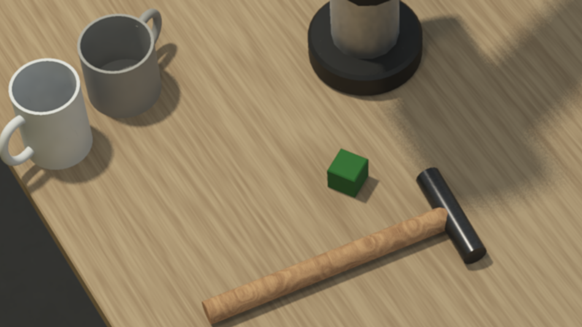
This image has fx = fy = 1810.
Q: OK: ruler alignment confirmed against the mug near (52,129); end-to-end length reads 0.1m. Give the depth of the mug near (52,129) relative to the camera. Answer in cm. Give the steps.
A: Actual size = 10.0 cm (given)
Edges: (43, 167), (53, 58)
Apparent size = √((53 - 43)² + (167 - 58)²) = 109 px
Depth = focal length × actual size / apparent size = 1810 × 10.0 / 109 = 166.1 cm
